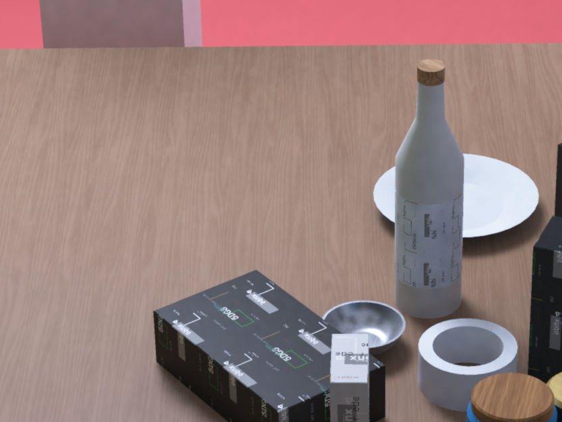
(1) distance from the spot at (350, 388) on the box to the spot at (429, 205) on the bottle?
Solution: 0.37m
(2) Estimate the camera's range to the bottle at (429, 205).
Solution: 2.42m
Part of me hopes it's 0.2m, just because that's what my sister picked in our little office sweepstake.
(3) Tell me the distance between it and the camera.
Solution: 2.42m
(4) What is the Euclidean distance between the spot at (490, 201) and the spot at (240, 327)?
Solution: 0.47m
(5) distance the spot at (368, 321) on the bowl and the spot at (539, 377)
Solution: 0.21m
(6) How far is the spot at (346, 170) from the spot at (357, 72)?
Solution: 0.27m
